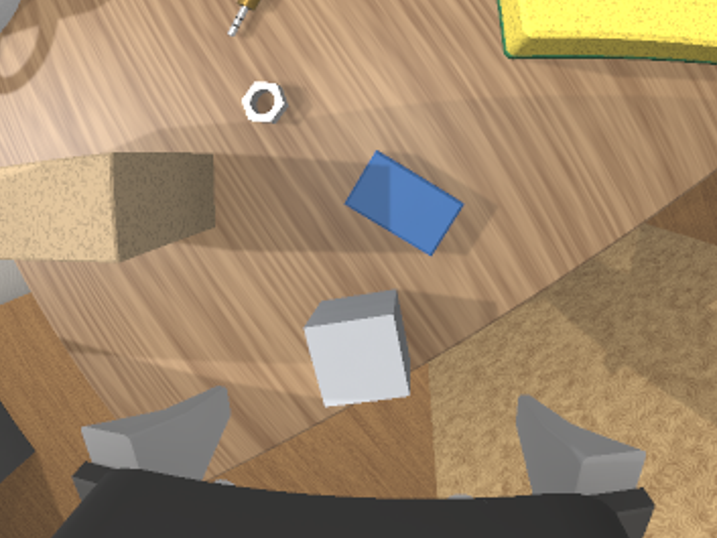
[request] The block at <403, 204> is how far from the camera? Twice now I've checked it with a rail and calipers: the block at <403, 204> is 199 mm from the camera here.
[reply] From what you told me, 199 mm.
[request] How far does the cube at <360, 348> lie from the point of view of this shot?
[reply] It's 192 mm away.
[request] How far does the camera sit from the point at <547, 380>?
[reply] Depth: 789 mm.
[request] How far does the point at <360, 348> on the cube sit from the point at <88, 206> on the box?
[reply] 121 mm
